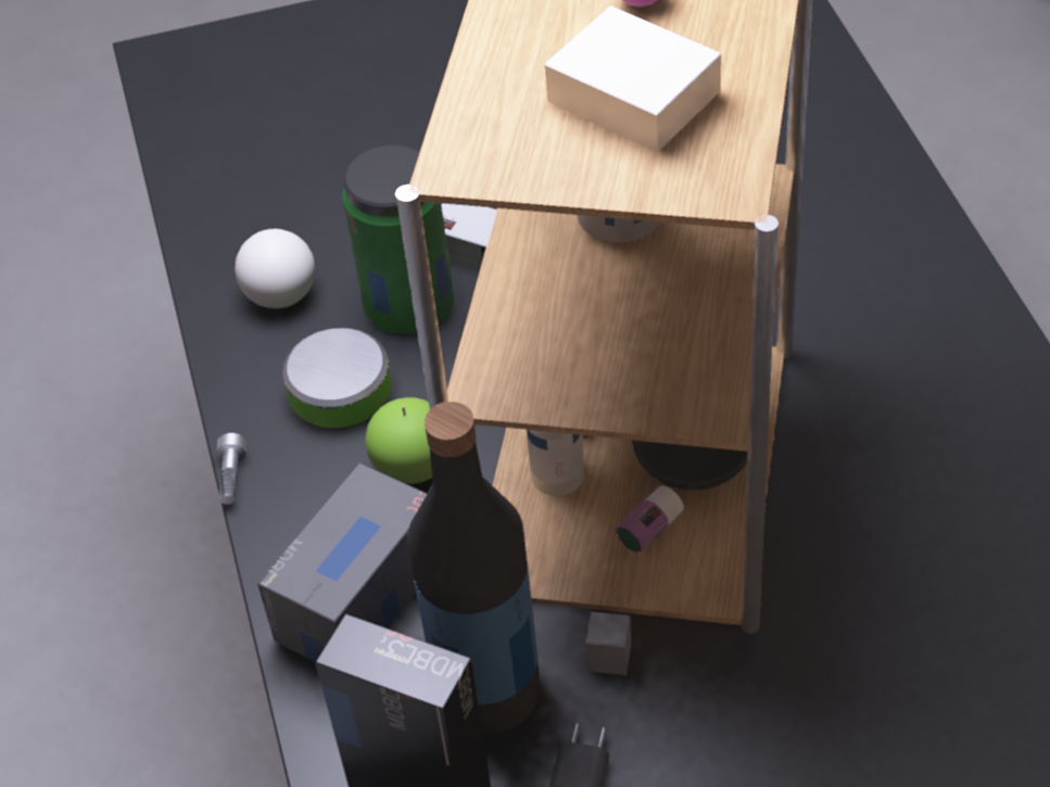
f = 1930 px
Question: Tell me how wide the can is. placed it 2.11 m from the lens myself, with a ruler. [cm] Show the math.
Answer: Distance from the camera ≈ 211.0 cm (from the question)
Endpoints: (285, 388), (388, 368)
Apparent size = √((388 - 285)² + (388 - 368)²) = 105 px
Physical size = distance from the camera × apparent size / focal length = 211.0 × 105 / 1930 = 11.5 cm
